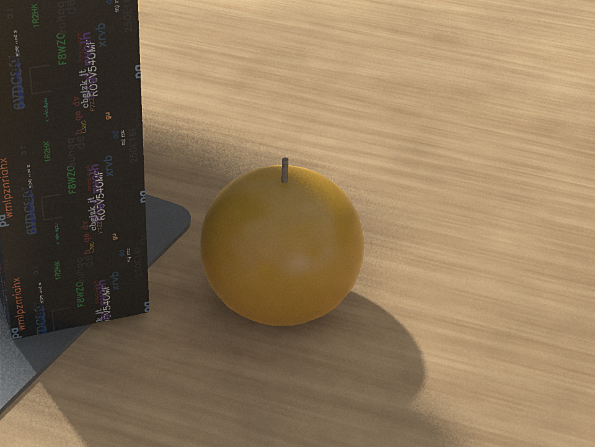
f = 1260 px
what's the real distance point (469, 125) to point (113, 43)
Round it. 26 cm
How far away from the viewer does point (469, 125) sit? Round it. 65 cm
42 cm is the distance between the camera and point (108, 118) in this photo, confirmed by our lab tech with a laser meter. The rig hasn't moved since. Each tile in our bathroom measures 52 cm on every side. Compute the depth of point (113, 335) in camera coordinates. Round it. 46 cm
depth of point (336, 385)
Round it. 45 cm
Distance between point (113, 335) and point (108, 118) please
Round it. 9 cm
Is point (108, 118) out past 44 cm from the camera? no
